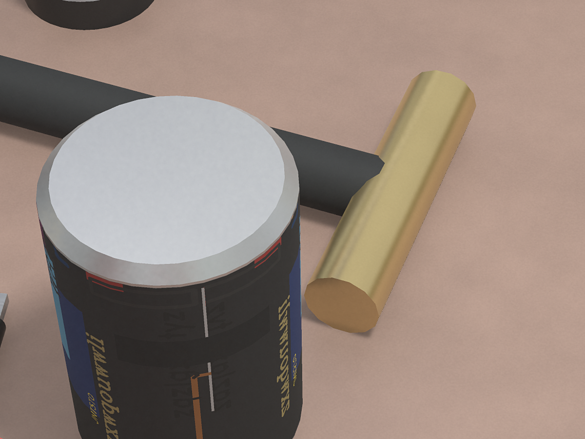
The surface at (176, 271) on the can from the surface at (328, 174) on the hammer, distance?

Around 15.3 centimetres.

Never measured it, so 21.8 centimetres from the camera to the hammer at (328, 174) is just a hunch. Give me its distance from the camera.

Around 57.3 centimetres.

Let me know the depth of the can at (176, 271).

Around 43 centimetres.

